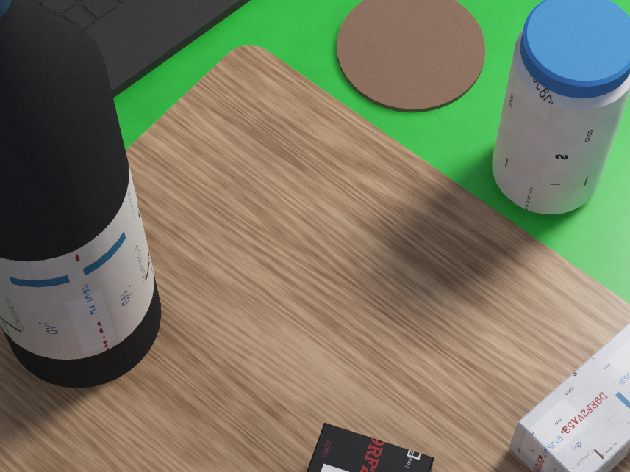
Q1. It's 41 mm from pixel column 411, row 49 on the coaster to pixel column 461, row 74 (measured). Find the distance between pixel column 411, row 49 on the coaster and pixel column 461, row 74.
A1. In the real scene, pixel column 411, row 49 on the coaster and pixel column 461, row 74 are separated by 41 mm, point to point.

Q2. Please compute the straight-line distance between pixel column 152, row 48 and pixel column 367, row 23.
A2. The Euclidean distance from pixel column 152, row 48 to pixel column 367, row 23 measures 156 mm.

